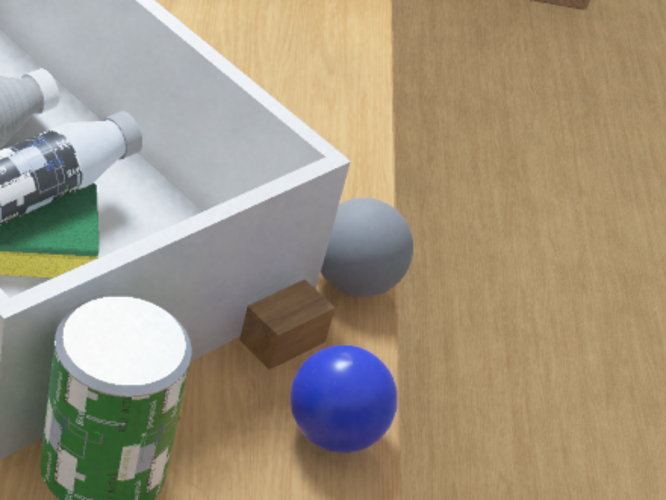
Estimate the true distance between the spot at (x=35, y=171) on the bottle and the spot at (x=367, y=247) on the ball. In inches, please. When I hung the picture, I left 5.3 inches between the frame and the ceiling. 8.6 inches
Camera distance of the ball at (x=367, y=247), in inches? 40.6 inches
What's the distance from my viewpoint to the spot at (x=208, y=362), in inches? 39.5 inches
